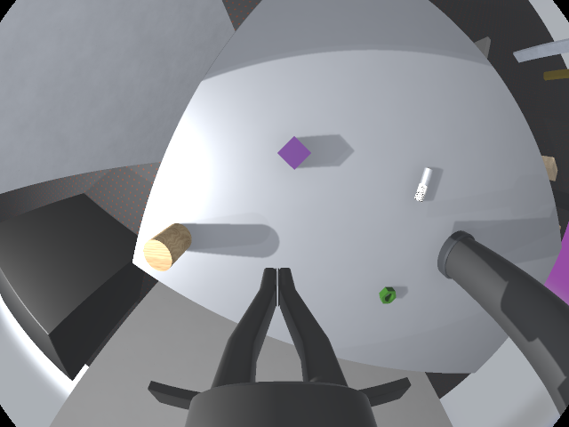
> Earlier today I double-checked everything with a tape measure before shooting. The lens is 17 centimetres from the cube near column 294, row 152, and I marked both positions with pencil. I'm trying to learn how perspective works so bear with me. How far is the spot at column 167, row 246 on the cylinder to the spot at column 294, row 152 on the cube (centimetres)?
Approximately 13.6 centimetres
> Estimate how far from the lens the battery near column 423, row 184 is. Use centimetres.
Approximately 18.7 centimetres
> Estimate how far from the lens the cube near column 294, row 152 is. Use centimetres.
17 centimetres
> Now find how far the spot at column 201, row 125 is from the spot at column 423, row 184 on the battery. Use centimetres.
Approximately 23 centimetres
